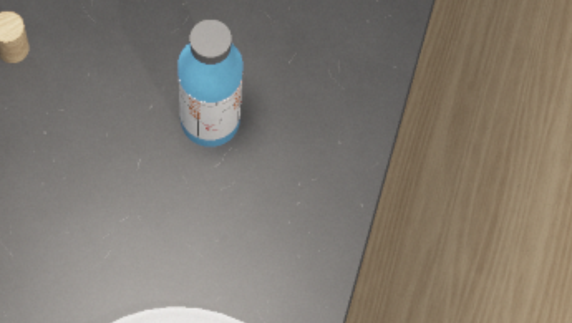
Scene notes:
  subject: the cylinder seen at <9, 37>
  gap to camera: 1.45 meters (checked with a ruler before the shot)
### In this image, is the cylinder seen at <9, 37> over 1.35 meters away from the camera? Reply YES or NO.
YES

